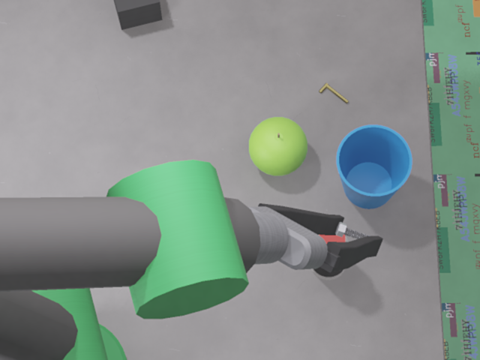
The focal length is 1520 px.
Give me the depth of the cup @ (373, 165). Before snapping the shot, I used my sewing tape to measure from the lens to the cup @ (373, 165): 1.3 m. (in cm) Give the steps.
Depth: about 130.0 cm, as given
No estimate is needed, so the answer is 130.0 cm.
